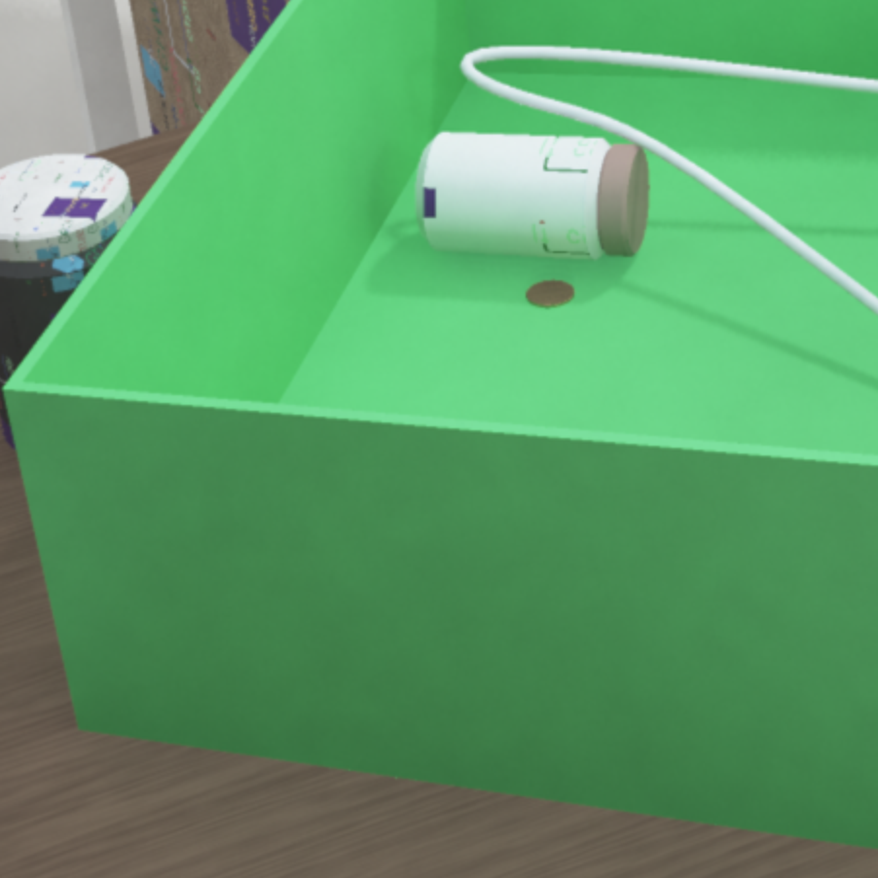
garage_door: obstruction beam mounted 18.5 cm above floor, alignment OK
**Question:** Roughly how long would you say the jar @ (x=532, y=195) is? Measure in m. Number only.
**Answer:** 0.12

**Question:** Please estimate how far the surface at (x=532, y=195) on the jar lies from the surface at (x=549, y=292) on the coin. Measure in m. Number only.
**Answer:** 0.05

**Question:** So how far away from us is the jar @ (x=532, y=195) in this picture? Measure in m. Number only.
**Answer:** 1.25

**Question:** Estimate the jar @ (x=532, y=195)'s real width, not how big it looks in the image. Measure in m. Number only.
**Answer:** 0.06

